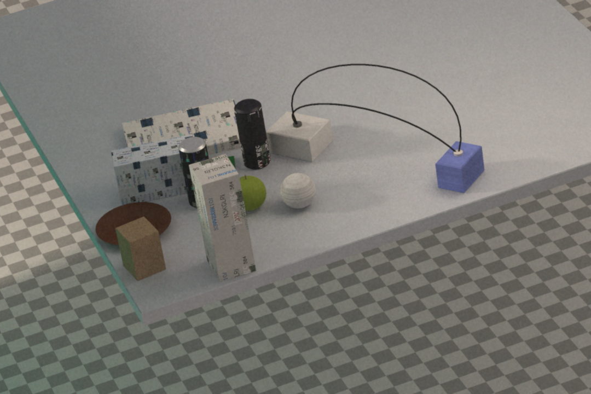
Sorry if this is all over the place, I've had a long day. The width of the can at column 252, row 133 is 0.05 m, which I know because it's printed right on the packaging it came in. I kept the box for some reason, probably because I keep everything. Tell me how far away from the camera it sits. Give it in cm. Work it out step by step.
Physical span = 5.0 cm, as given
Opposite edges: (239, 136), (265, 131)
Span in pixels = sqrt((265 - 239)**2 + (136 - 131)**2) = 26 px
Focal length ~ 2490 px
Depth = focal length * physical span / span in pixels = 2490 * 5.0 / 26 = 478.8 cm
